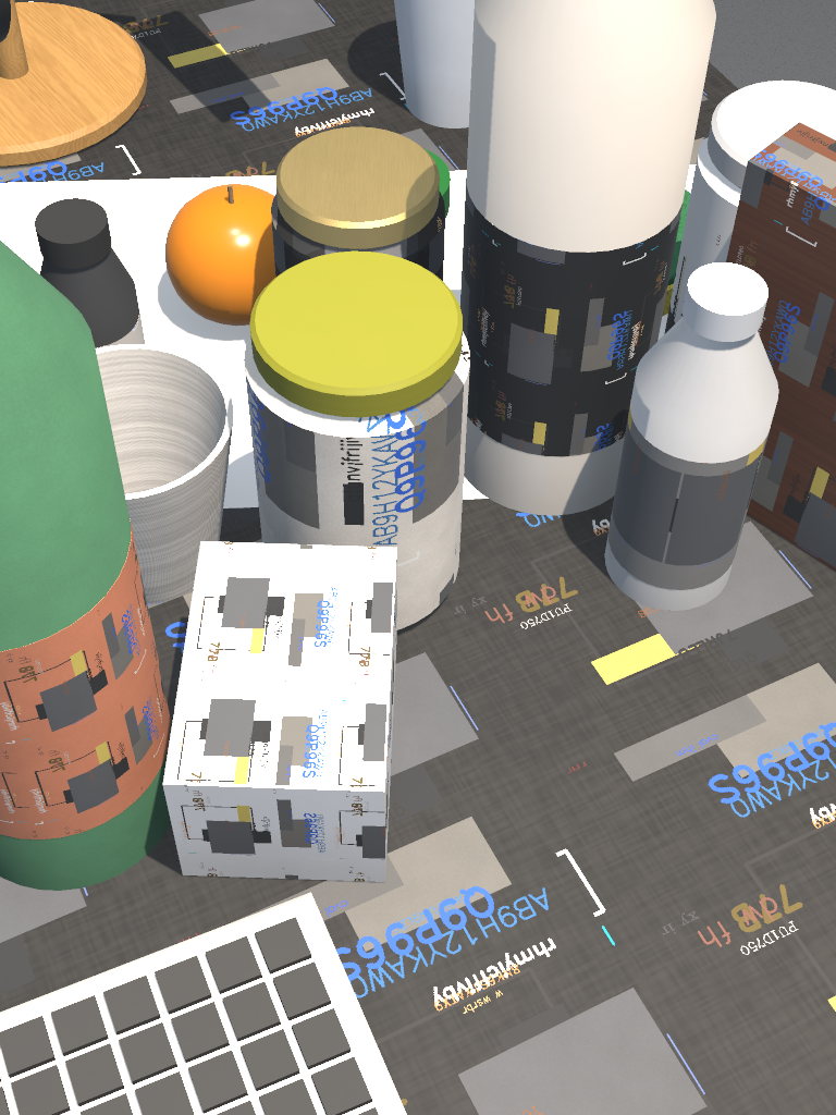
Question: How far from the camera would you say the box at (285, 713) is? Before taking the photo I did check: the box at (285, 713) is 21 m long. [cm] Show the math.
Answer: 21 m can't be right, so I'll go by the picture.
Physical span ≈ 13.0 cm
Endpoints: (272, 877), (287, 544)
Span in the image = √((287 − 272)² + (877 − 544)²) = 333 px
Focal length ≈ 1530 px
Distance from the camera = focal length × physical span ÷ span in the image = 1530 × 13.0 ÷ 333 = 59.7 cm
